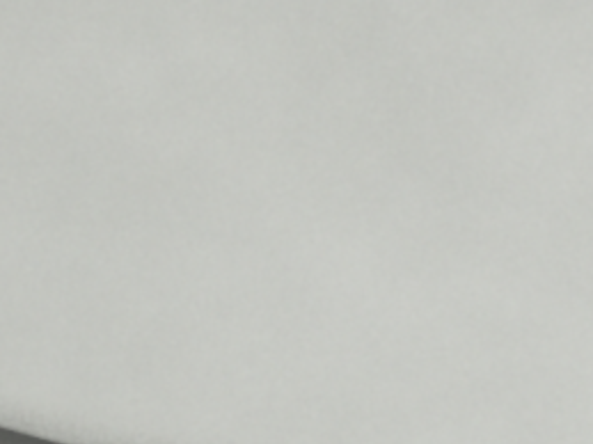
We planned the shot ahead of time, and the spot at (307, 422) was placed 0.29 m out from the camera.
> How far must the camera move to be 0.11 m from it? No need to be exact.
It works out to 0.18 m.
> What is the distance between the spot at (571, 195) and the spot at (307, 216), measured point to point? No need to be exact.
I get 0.06 m.
